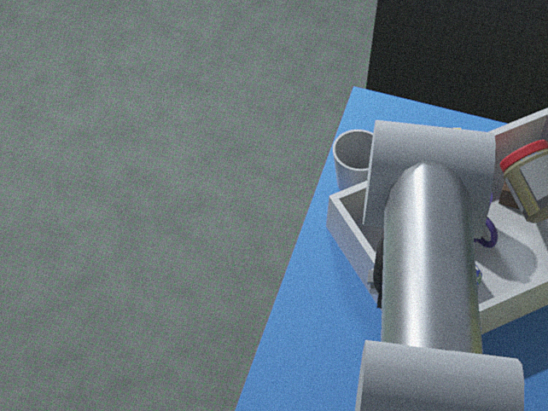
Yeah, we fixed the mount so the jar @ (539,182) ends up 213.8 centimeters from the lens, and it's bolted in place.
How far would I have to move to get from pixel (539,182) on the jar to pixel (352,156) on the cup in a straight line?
The vector from pixel (539,182) on the jar to pixel (352,156) on the cup has a length of 35.4 centimeters.

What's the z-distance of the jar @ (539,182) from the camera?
Relative to the camera, the jar @ (539,182) sits at a depth of 213.8 centimeters.

